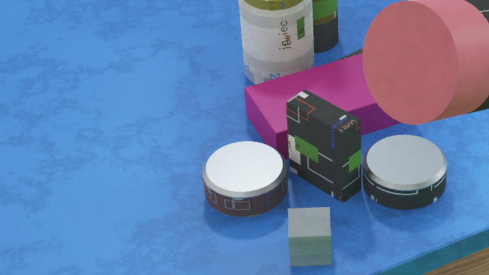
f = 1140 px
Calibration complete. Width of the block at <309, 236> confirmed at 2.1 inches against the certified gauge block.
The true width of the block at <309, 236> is 2.1 inches.
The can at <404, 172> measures 4.5 inches across.
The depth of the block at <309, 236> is 56.5 inches.
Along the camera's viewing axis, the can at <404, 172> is 60.5 inches out.
